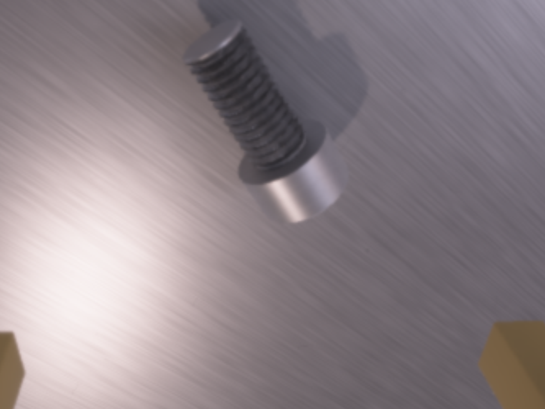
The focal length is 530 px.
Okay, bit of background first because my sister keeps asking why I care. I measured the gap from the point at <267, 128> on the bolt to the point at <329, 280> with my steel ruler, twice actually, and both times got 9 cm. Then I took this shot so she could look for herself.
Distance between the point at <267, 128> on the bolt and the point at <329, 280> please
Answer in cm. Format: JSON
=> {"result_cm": 9}
